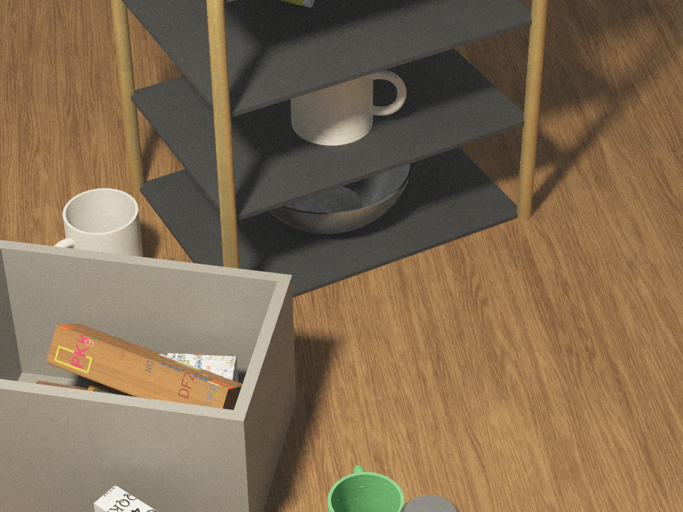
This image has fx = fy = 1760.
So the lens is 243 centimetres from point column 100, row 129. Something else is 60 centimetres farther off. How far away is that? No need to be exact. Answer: 303 centimetres
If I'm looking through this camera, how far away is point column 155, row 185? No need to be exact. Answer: 232 centimetres
